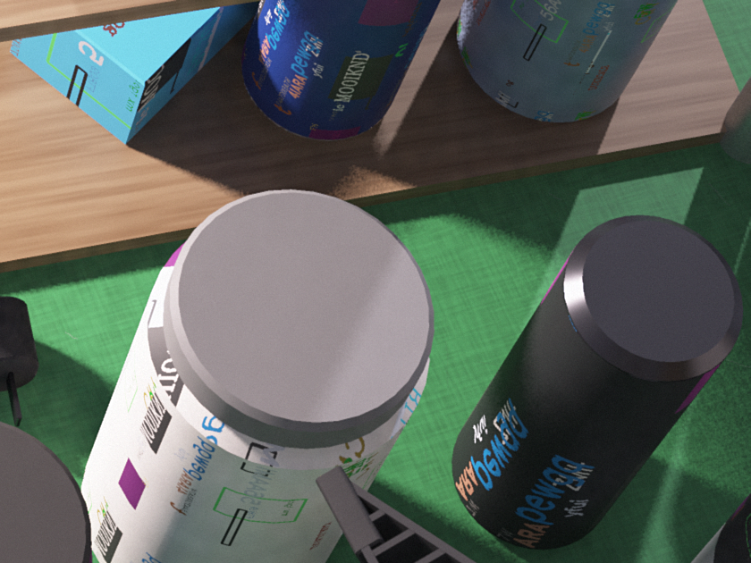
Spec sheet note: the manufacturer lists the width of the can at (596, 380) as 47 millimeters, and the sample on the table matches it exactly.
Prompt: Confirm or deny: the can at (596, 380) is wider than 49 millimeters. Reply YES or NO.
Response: NO.

